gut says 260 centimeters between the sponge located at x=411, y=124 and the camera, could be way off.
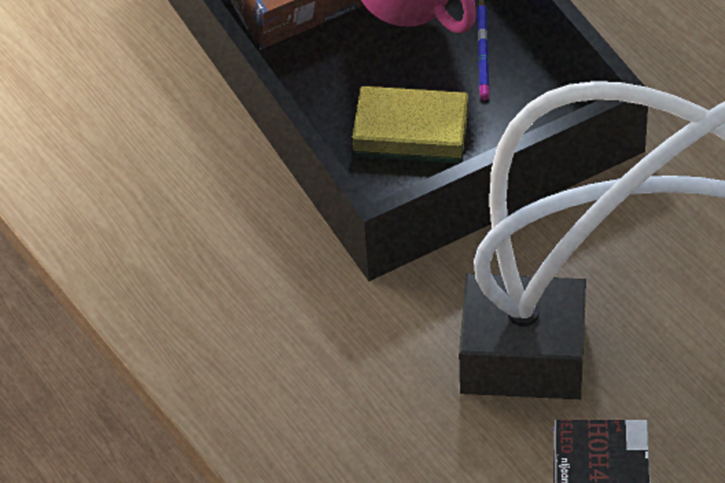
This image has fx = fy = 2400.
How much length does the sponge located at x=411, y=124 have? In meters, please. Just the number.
0.09
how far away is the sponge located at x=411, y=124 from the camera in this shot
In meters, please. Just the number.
1.96
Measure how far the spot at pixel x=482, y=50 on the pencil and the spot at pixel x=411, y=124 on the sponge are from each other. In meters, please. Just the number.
0.12
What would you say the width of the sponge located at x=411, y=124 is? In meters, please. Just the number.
0.06
